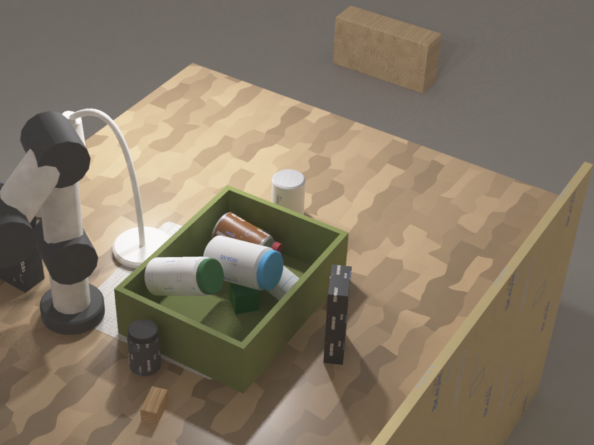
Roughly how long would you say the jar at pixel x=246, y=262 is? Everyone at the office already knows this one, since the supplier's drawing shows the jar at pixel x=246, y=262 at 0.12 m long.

0.12 m

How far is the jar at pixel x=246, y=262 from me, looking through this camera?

1.65 m

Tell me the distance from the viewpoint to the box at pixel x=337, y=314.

1.59 m

